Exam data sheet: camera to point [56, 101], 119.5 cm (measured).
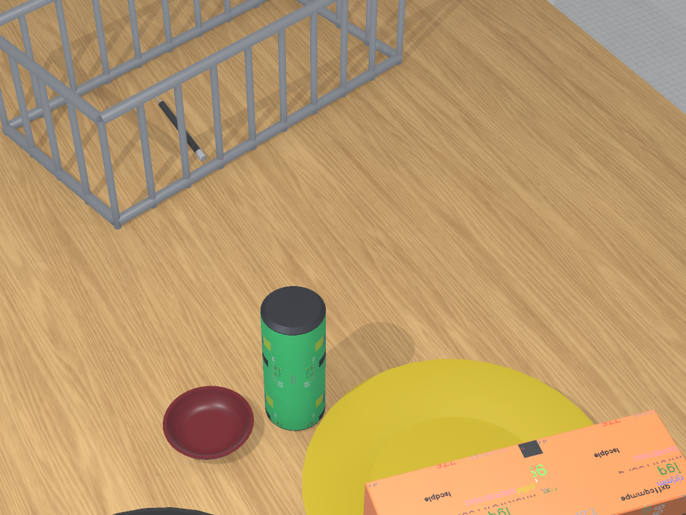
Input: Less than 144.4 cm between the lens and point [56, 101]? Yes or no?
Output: yes
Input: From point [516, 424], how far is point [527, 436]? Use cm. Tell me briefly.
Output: Straight line: 1.3 cm.
